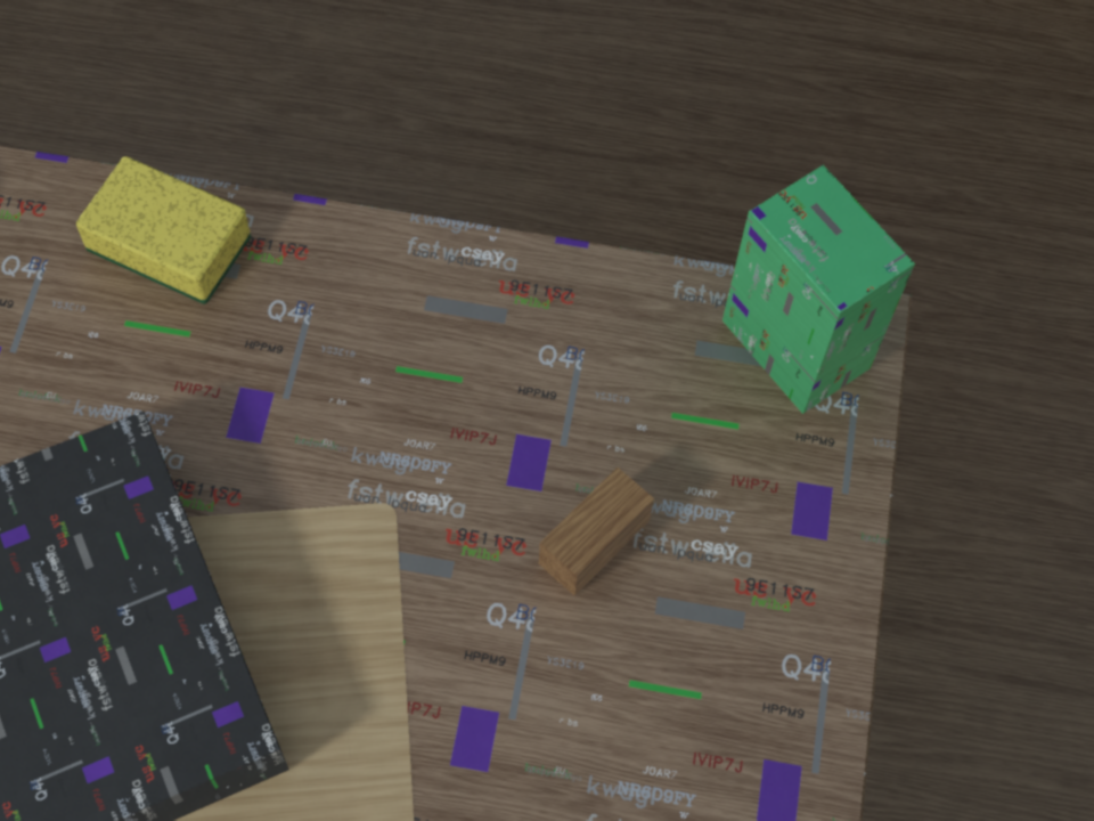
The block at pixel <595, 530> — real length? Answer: About 0.087 m
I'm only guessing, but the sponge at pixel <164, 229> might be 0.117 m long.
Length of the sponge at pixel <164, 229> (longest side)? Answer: About 0.114 m
